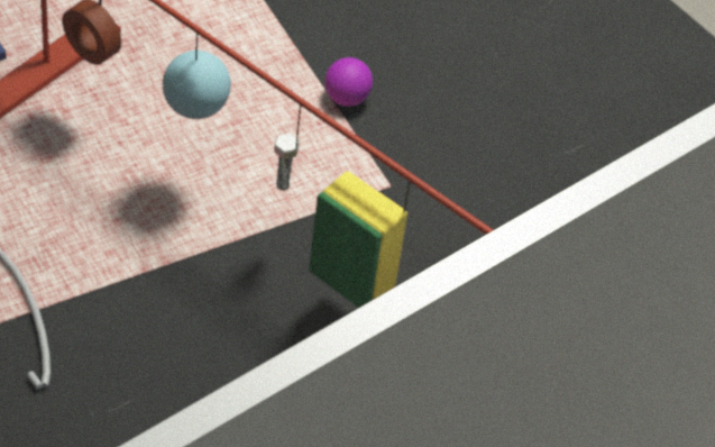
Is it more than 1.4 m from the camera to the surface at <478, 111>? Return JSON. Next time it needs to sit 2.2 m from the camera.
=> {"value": true}
